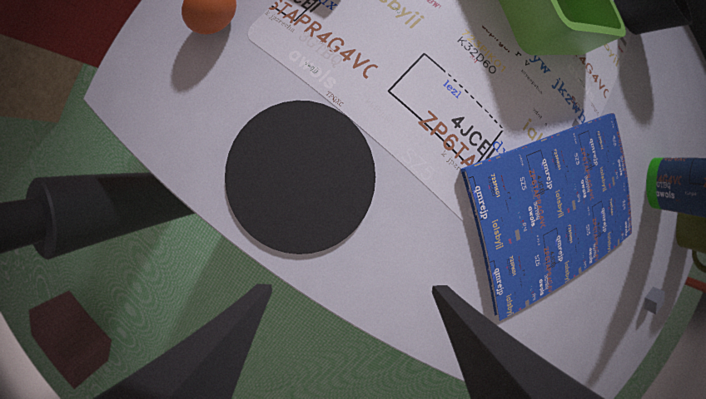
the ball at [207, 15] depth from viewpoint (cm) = 13
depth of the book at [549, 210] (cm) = 16.6
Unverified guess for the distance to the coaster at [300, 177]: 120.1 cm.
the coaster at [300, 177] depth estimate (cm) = 16.8
